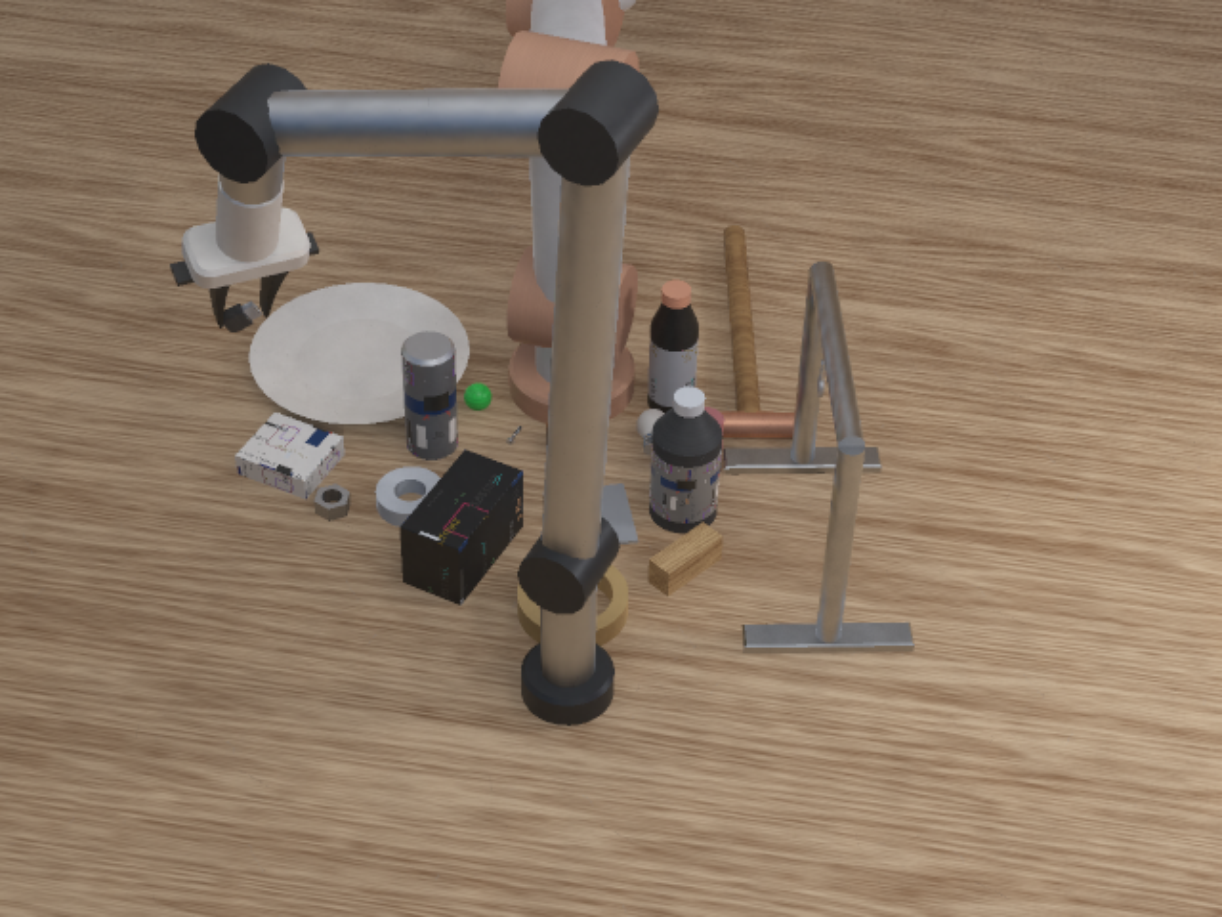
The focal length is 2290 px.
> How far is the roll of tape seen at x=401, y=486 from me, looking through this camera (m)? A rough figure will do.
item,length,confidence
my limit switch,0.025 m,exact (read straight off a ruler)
About 2.3 m.
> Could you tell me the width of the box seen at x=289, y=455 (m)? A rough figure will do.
Around 0.1 m, I'd say.
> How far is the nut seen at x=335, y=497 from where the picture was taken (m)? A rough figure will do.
Roughly 2.3 m.
